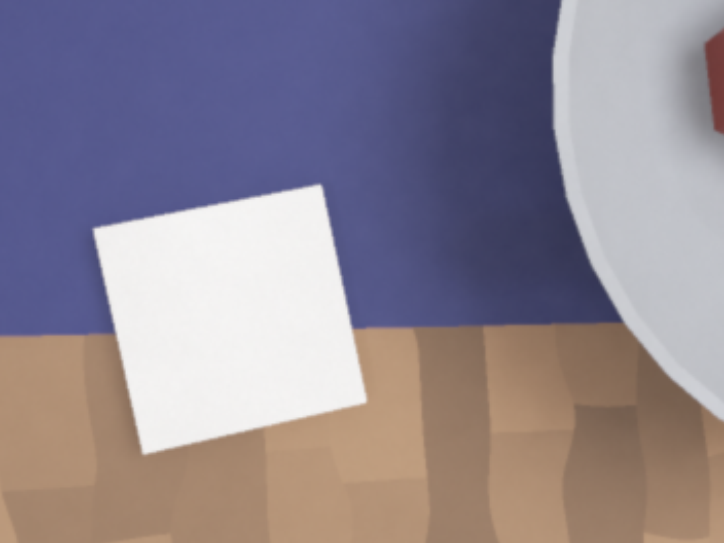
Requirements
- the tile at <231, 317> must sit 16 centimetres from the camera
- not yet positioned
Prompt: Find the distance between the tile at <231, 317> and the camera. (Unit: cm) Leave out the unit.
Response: 20.6

